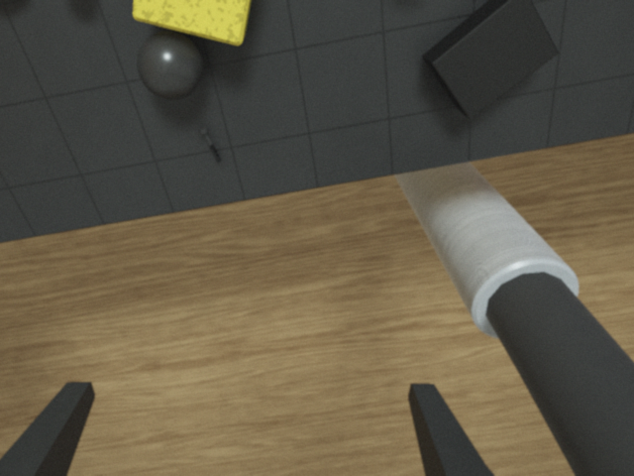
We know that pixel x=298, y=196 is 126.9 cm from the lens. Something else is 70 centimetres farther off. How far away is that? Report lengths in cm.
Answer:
196.9
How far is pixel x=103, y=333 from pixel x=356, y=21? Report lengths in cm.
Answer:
148
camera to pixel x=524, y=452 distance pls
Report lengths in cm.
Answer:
200.1
